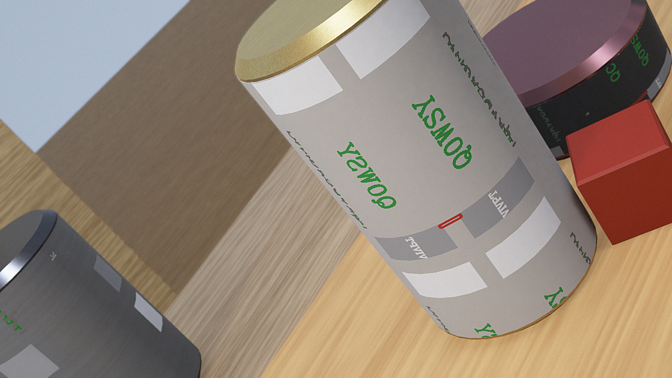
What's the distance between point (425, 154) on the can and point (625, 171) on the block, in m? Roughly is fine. 0.07
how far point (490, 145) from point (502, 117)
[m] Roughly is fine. 0.01
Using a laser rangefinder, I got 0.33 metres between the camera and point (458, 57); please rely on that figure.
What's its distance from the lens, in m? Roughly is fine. 0.33
